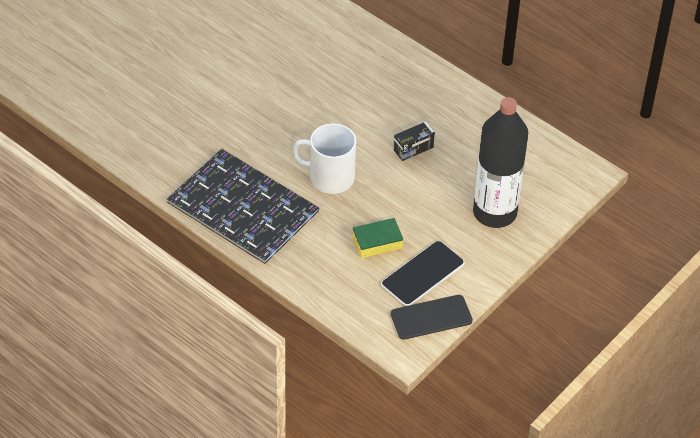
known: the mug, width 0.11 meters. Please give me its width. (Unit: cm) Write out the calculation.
True size ≈ 11.0 cm (from the question)
So the width is 11.0 cm.
